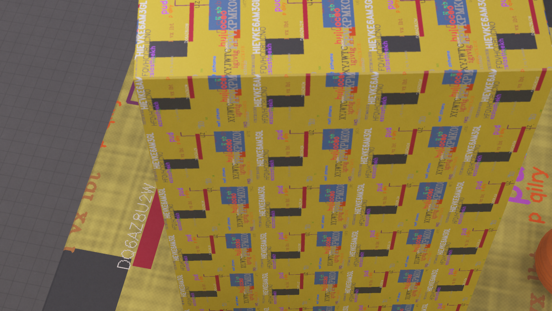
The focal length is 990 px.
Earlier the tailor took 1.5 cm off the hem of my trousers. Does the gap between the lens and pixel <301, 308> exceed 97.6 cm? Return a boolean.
False

